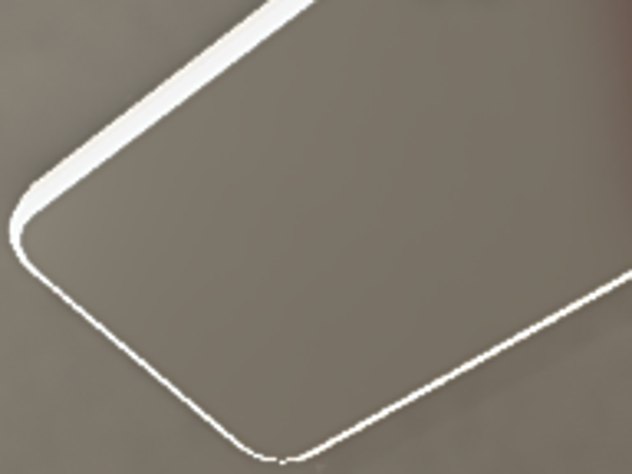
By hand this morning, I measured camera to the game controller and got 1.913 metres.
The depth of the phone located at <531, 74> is 0.175 metres.
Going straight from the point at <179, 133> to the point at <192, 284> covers 0.029 metres.
